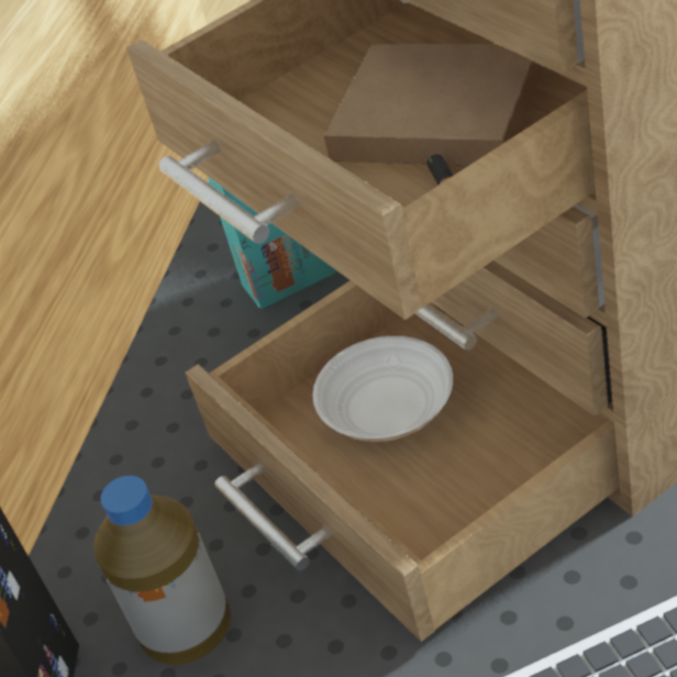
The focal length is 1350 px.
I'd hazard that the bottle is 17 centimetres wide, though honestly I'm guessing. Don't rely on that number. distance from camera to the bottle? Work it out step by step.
True span ≈ 6.6 cm
Endpoints: (112, 591), (203, 545)
Apparent span = sqrt((203 - 112)^2 + (591 - 545)^2) = 102 px
Distance from the camera = focal length * true span / apparent span = 1350 * 6.6 / 102 = 87.4 cm
